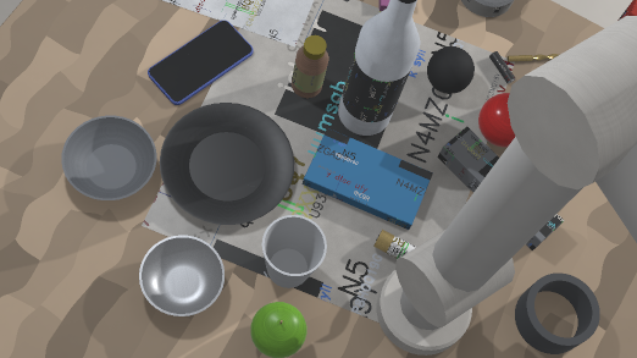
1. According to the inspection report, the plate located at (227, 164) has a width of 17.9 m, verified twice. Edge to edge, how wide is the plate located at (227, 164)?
17.9 m can't be right. It looks like about 17.9 cm.
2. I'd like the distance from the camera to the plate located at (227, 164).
It's 124.3 cm away.
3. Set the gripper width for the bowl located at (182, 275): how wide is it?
Around 10.7 cm across.
